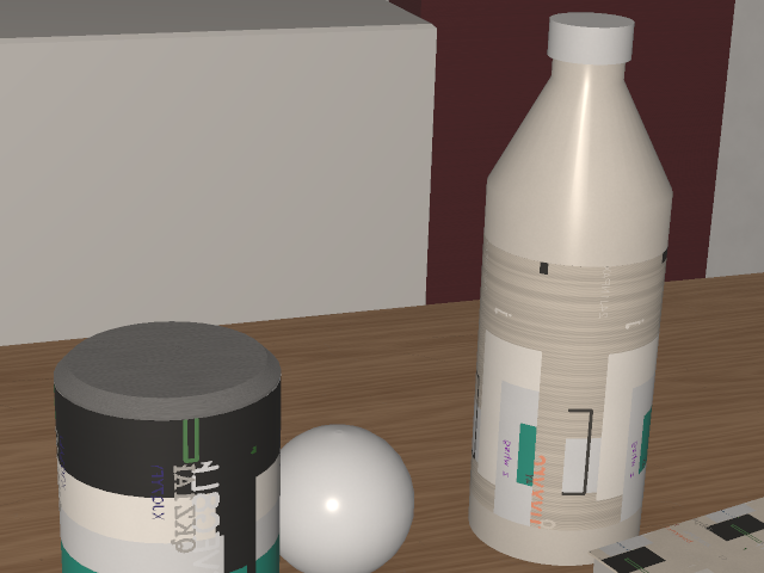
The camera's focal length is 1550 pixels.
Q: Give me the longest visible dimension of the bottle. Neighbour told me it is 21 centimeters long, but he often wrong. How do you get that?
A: Depth ≈ 57.2 cm
Edges: (544, 564), (596, 13)
Size in pixels = √((596 − 544)² + (564 − 13)²) = 553 px
Actual size = depth × size in pixels / focal length = 57.2 × 553 / 1550 = 20.4 cm
